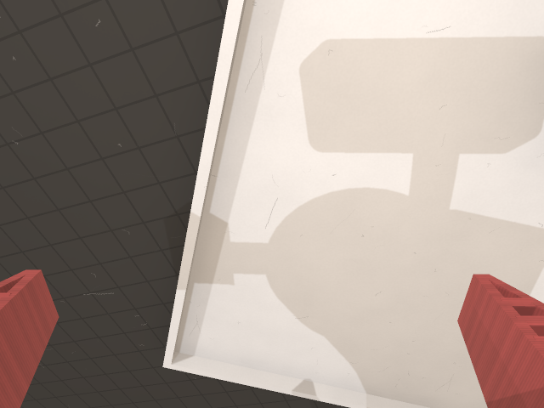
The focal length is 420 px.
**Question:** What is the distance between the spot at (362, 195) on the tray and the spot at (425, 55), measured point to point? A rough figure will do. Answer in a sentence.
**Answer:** I'd say 2 inches.

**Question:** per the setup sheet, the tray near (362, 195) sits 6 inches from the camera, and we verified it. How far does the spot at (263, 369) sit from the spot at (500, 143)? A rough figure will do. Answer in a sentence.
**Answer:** I get 6 inches.

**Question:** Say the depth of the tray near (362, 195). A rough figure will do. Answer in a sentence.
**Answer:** No need to estimate: it's 6 inches.

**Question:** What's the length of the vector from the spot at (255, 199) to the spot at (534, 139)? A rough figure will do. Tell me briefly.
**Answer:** 4 inches

